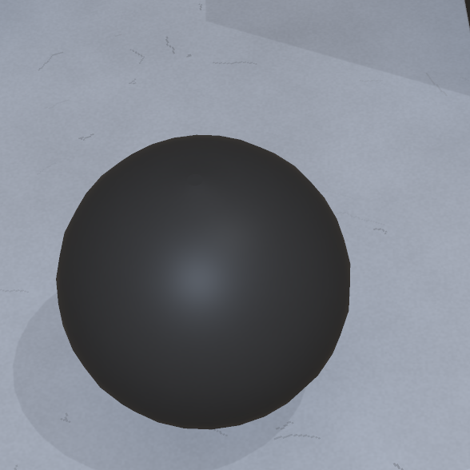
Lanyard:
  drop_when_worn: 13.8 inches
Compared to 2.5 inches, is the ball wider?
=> no
